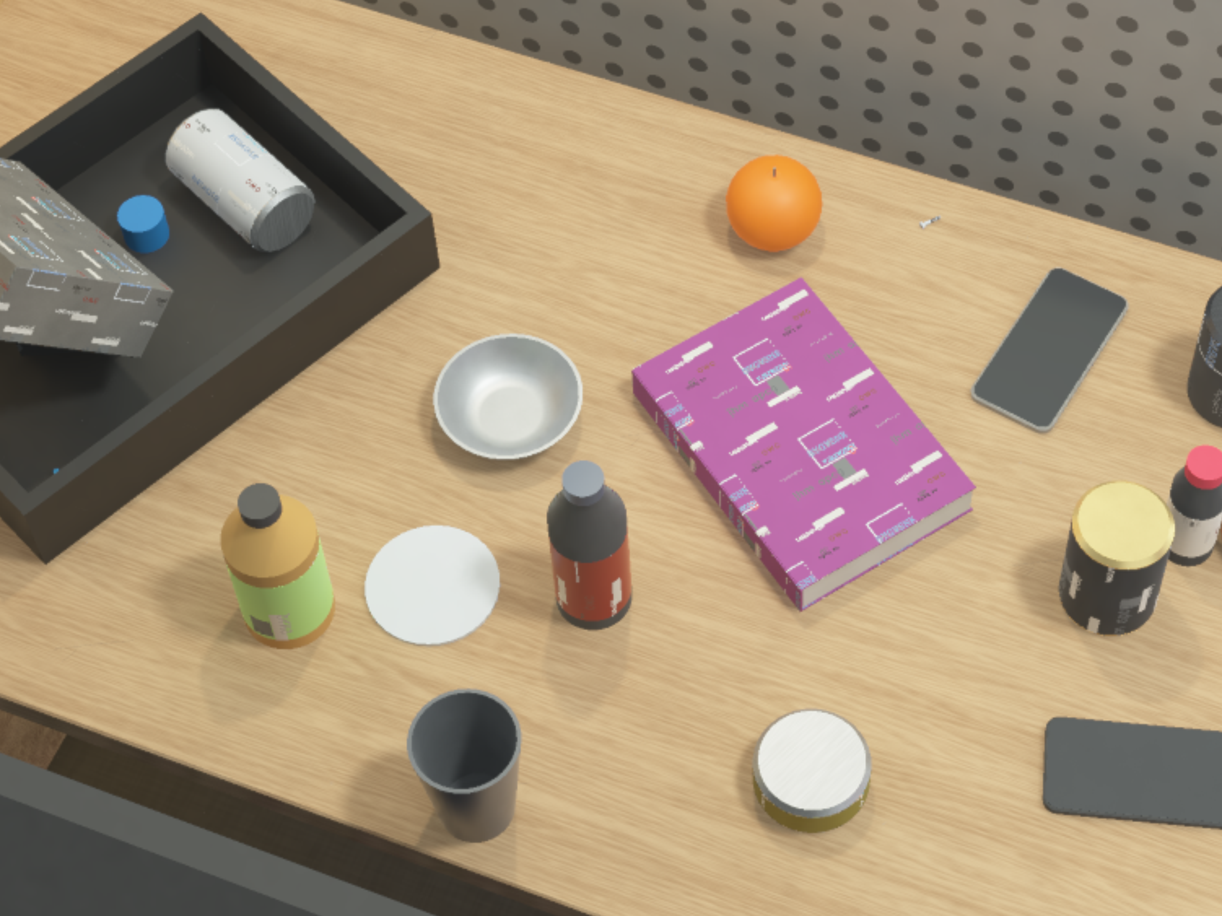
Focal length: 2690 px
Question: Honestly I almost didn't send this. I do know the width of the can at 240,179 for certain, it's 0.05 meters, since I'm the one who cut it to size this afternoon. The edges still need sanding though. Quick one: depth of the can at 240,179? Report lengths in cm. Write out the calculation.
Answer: Actual size ≈ 5.0 cm (given)
Opposite edges: (213, 209), (265, 150)
Size in pixels = √((265 − 213)² + (209 − 150)²) = 79 px
Distance from the camera = focal length × actual size ÷ size in pixels = 2690 × 5.0 ÷ 79 = 170.3 cm
